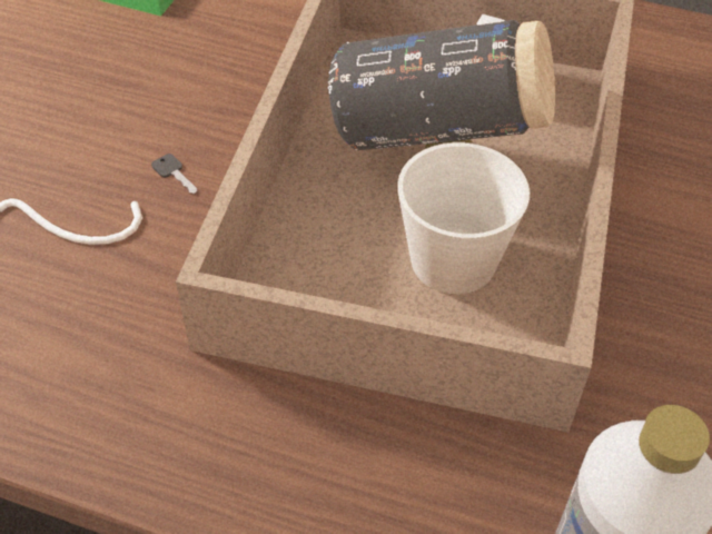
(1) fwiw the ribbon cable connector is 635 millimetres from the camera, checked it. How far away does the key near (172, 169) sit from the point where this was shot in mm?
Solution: 791 millimetres
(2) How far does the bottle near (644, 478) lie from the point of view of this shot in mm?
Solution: 478 millimetres
